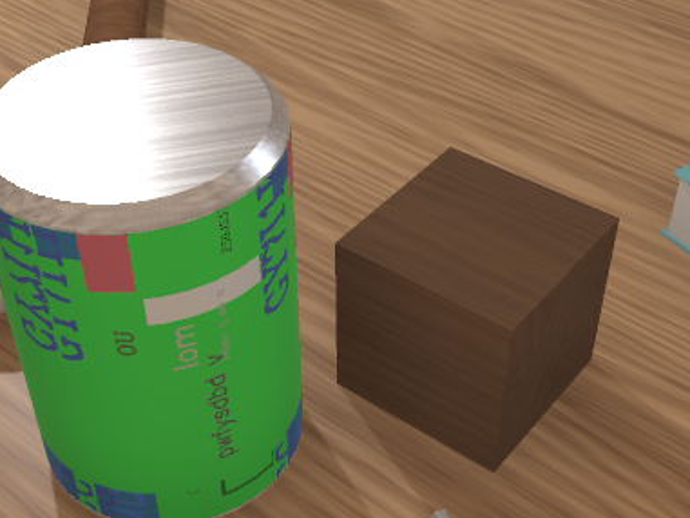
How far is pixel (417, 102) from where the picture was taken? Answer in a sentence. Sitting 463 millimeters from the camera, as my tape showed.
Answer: Pixel (417, 102) sits 463 millimeters from the camera.
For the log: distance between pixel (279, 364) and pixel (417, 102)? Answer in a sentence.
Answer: Pixel (279, 364) and pixel (417, 102) are 198 millimeters apart.
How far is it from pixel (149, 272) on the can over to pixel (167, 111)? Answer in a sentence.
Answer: The straight-line distance between pixel (149, 272) on the can and pixel (167, 111) is 40 millimeters.
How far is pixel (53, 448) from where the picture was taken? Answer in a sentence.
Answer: The range from the camera to pixel (53, 448) is 302 millimeters.
